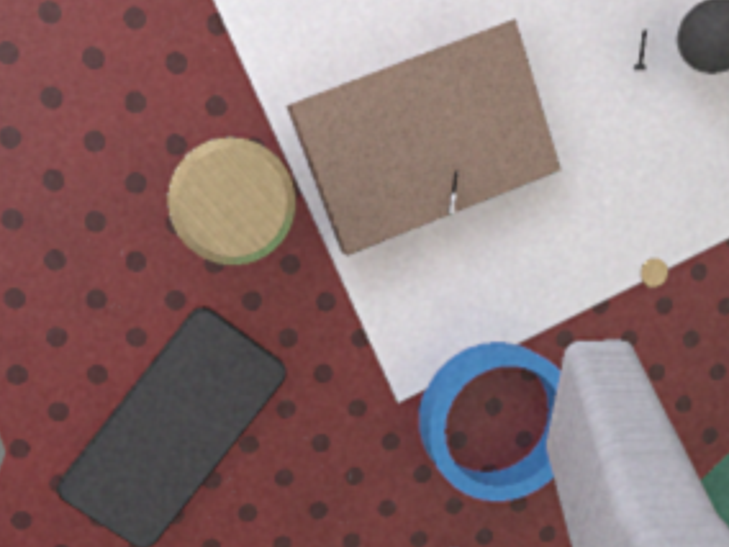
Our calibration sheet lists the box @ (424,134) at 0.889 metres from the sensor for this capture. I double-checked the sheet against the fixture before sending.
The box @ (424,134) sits 0.889 metres from the camera.
